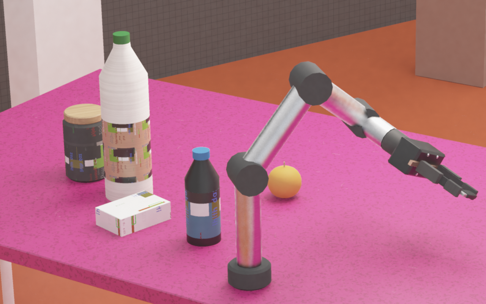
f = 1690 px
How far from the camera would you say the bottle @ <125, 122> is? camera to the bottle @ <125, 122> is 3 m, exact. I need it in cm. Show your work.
Depth ≈ 300.0 cm (from the question)
No estimate is needed, so the answer is 300.0 cm.
